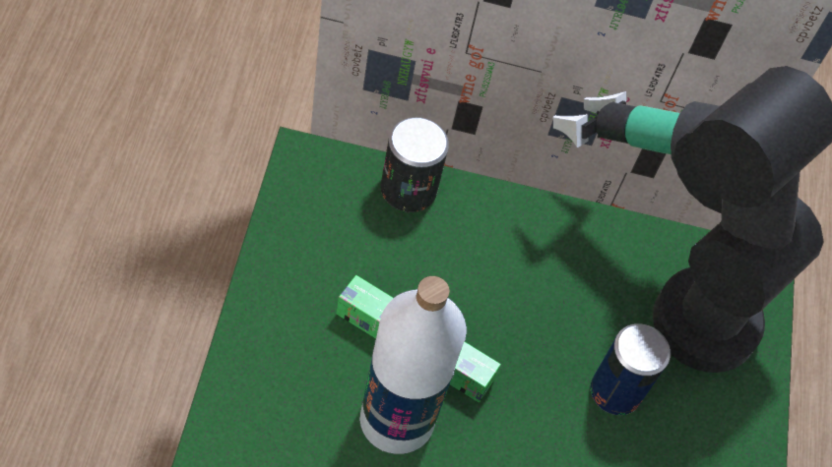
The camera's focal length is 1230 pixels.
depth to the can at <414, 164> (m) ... 1.5
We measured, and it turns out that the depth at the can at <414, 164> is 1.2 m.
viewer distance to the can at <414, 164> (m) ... 1.2
